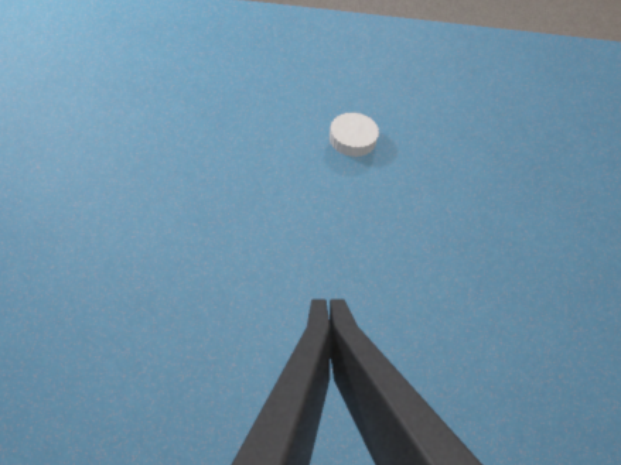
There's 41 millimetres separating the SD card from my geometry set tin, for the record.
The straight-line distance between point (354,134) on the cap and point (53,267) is 251 millimetres.
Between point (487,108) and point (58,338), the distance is 402 millimetres.
